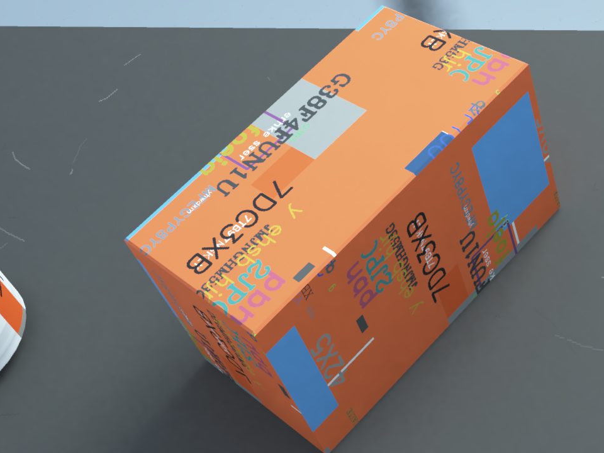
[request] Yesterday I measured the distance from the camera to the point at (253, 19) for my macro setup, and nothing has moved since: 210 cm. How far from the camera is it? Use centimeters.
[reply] 210 cm
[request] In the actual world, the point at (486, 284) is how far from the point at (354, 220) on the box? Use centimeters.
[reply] About 7.7 cm
